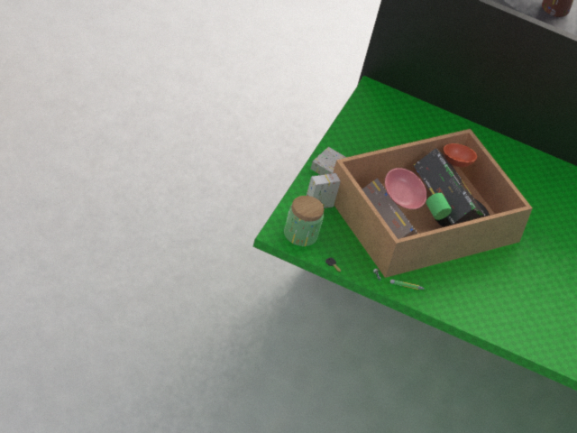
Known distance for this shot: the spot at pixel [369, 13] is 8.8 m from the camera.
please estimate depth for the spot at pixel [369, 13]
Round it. 8.8 m.
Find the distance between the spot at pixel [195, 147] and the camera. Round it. Roughly 8 m.
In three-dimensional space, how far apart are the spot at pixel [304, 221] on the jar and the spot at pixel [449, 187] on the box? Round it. Roughly 0.5 m.
